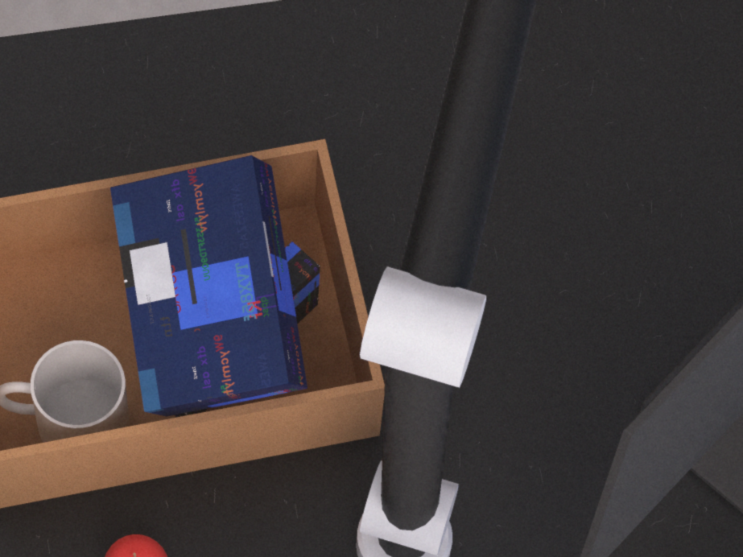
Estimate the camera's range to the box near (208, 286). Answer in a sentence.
Seen from the camera, the box near (208, 286) lies at a depth of 249 cm.
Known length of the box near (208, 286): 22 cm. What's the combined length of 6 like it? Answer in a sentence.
That would be 132 cm.
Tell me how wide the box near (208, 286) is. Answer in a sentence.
The width of the box near (208, 286) is 15 cm.
